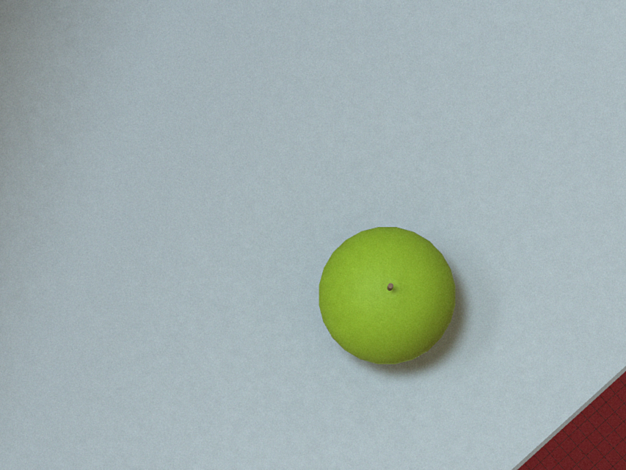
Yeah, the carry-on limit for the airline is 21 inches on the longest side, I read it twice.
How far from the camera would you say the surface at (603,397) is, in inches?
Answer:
72.6
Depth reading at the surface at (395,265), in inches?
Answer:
36.2
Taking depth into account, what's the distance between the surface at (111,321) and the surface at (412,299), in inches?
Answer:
6.2
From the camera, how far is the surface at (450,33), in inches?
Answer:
39.3
